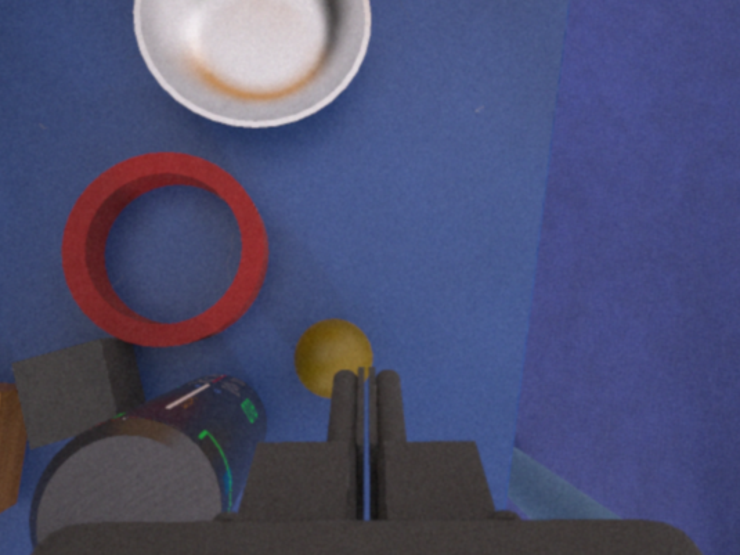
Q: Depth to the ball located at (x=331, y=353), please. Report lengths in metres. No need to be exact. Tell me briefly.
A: Seen from the camera, the ball located at (x=331, y=353) lies at a depth of 0.25 metres.
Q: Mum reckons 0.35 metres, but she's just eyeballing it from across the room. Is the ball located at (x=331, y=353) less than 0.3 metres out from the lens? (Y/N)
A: Y
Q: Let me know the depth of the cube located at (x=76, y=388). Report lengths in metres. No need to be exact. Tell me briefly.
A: The distance between the lens and the cube located at (x=76, y=388) is 0.24 metres.
